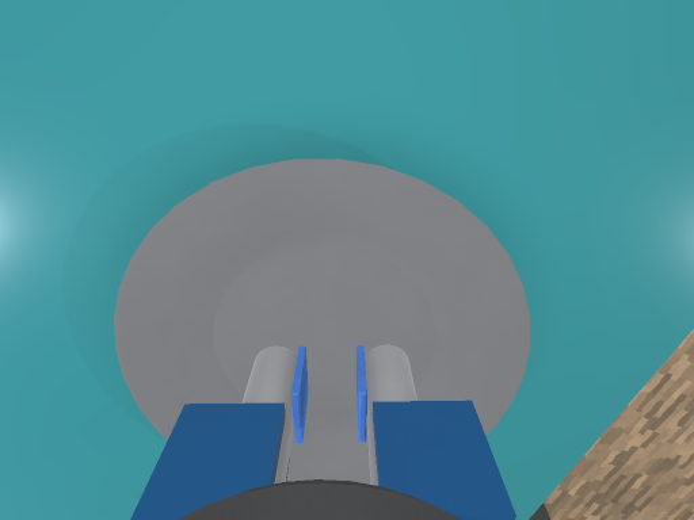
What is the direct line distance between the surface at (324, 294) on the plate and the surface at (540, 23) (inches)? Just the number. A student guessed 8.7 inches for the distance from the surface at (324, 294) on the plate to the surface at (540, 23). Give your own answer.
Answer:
7.2
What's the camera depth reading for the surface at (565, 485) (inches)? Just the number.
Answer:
67
